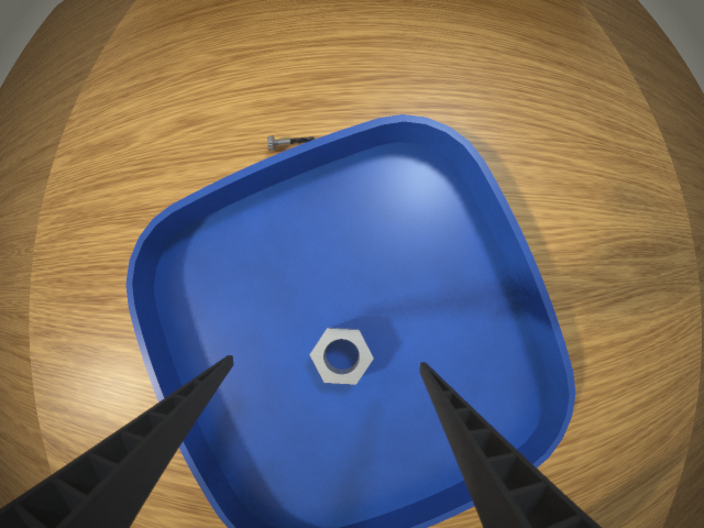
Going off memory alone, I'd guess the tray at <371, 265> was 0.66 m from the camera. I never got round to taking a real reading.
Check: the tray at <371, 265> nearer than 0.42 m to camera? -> yes
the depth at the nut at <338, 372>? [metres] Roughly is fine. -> 0.17 m
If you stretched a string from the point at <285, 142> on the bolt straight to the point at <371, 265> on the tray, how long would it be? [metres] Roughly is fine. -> 0.11 m
